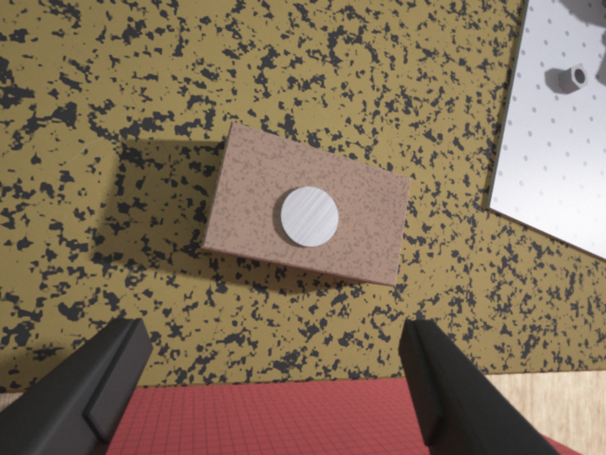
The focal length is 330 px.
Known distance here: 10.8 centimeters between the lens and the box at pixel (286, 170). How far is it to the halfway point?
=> 5.4 centimeters
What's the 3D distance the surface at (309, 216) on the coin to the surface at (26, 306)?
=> around 9 centimeters
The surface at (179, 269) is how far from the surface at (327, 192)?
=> around 5.7 centimeters
